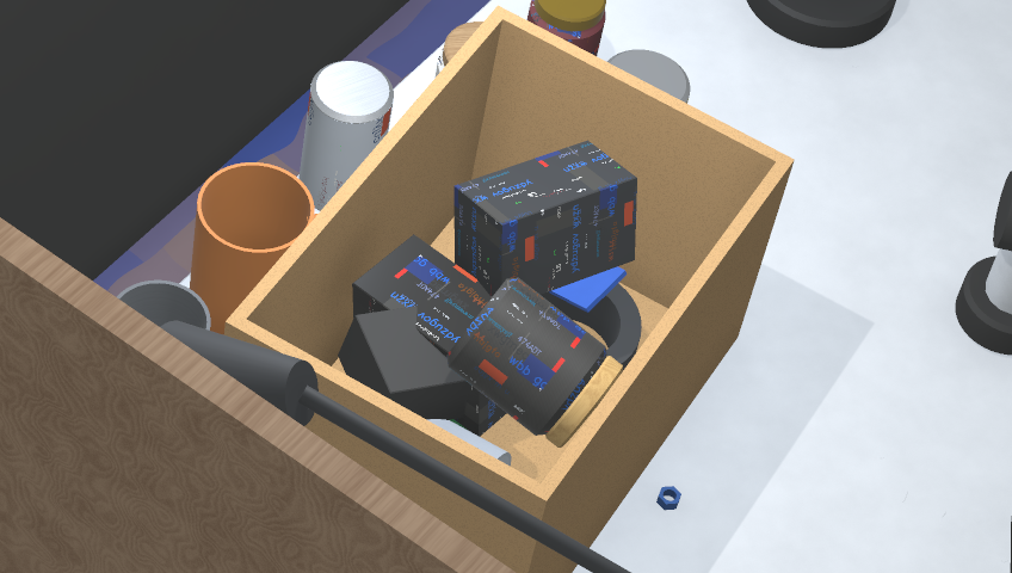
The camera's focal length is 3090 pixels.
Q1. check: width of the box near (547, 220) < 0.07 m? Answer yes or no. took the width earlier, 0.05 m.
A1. yes

